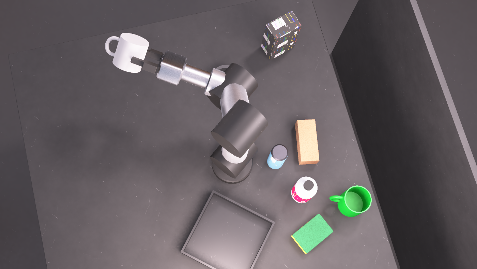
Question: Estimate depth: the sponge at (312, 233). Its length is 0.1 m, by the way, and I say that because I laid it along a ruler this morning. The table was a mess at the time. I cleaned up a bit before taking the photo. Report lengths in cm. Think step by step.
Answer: Actual size ≈ 10.0 cm, as given
Opposite edges: (298, 245), (326, 222)
Size in the image = √((326 - 298)² + (245 - 222)²) = 36 px
Focal length ≈ 600 px
Depth = focal length · actual size / size in the image = 600 · 10.0 / 36 = 166.7 cm
